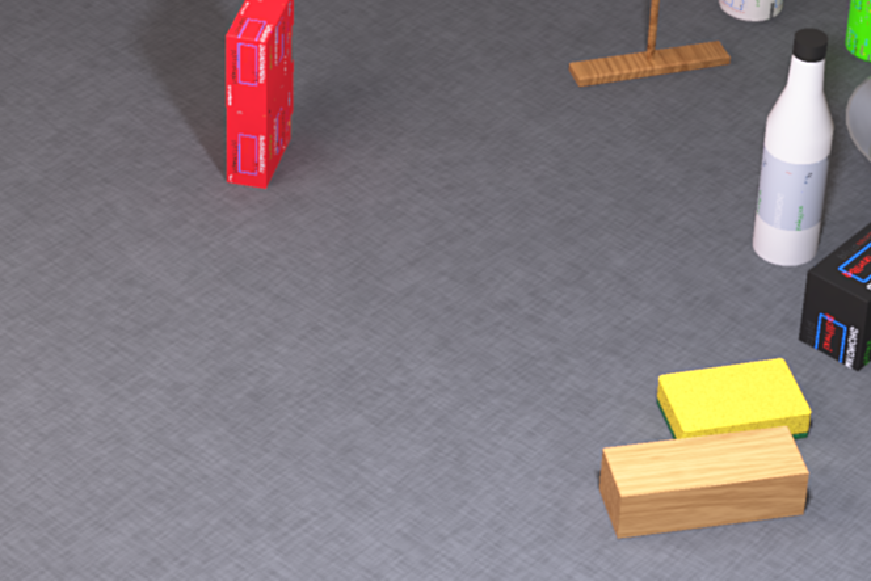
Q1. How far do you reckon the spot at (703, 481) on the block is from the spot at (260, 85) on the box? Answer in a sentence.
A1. I'd say 0.59 metres.

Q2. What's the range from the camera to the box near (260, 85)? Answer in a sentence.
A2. It's 2.81 metres away.

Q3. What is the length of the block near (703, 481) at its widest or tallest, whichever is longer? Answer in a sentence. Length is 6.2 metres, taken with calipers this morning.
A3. About 0.17 metres, going by the photo. Is 6.2 metres a typo?

